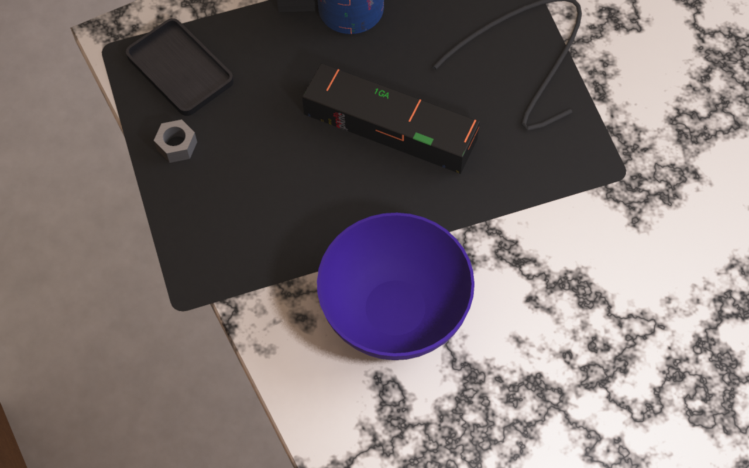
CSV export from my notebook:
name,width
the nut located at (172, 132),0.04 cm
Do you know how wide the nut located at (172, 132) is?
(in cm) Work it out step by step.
0.04 cm can't be right, so I'll go by the picture.
Depth ~ 133.0 cm
Opposite edges: (156, 145), (195, 137)
Span in the image = sqrt((195 - 156)**2 + (145 - 137)**2) = 40 px
Focal length ~ 1240 px
Physical span = depth * span in the image / focal length = 133.0 * 40 / 1240 = 4.3 cm
